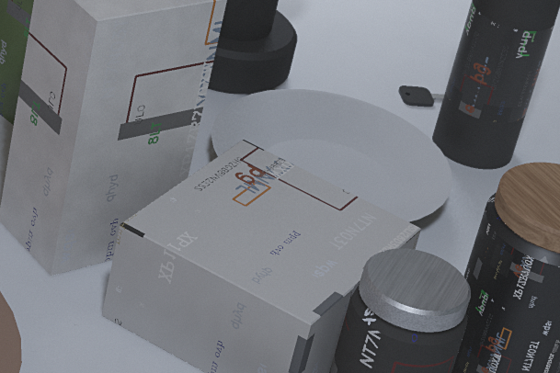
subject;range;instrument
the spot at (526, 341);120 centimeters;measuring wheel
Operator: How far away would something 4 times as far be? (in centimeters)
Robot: 480 centimeters
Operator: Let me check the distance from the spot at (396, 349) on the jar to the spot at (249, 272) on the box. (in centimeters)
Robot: about 10.8 centimeters
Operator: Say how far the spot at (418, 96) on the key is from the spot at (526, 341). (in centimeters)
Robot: about 38.6 centimeters
